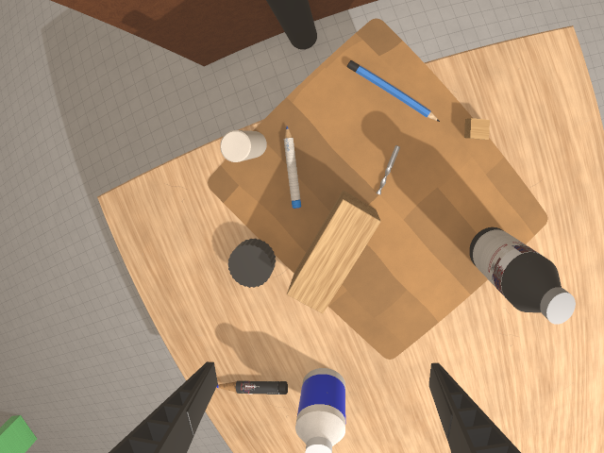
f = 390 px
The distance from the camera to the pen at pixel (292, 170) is 44.7 centimeters.
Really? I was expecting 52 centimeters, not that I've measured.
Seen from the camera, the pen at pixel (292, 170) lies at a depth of 44.7 centimeters.
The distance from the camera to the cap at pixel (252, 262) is 45.9 centimeters.
